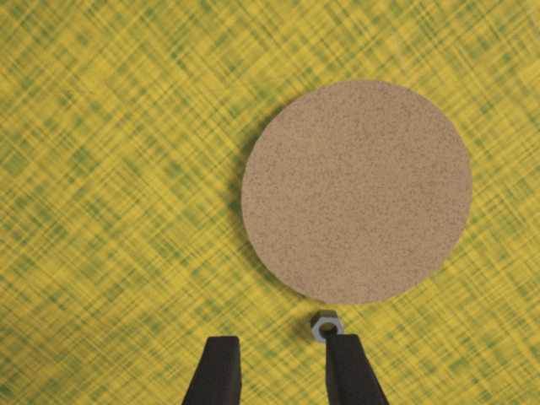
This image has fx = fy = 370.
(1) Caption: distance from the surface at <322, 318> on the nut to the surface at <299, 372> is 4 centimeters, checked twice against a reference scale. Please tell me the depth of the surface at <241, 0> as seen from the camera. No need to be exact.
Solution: 16 centimeters
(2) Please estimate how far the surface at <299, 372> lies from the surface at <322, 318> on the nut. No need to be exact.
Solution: 4 centimeters
